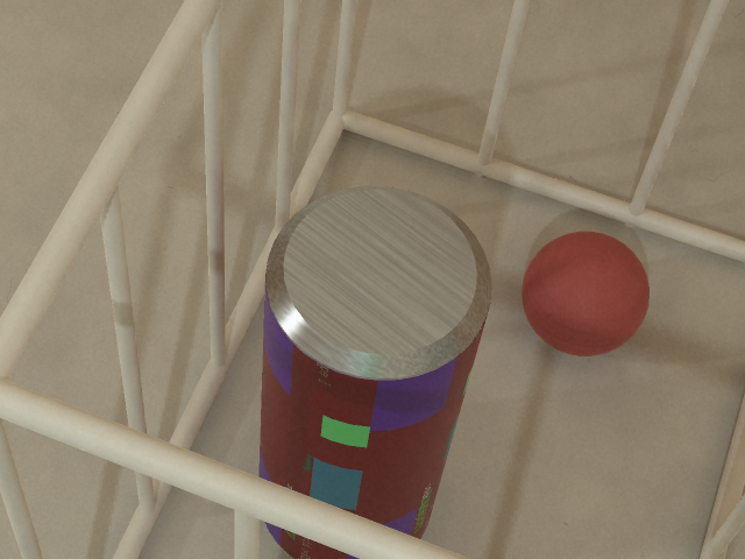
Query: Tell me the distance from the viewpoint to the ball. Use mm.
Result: 462
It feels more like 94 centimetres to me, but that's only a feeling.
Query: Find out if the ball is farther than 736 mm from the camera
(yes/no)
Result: No.
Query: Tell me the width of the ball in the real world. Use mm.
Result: 39
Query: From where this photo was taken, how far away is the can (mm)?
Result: 339
